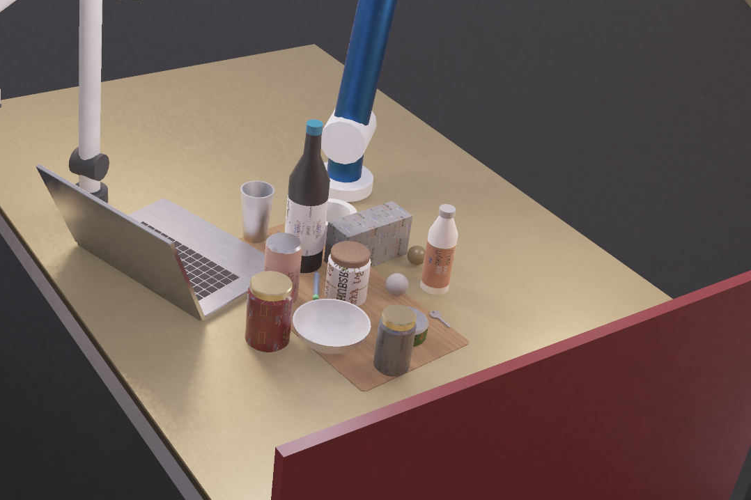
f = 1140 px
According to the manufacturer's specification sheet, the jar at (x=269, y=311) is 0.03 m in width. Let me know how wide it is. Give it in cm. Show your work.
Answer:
True size ≈ 3.0 cm (from the question)
So the width is 3.0 cm.
